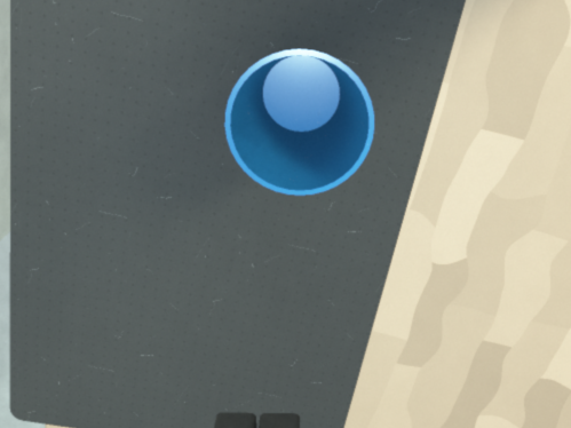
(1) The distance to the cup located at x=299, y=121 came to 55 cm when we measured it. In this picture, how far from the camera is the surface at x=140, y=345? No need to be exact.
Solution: 66 cm
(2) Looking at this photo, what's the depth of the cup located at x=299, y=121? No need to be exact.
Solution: 55 cm
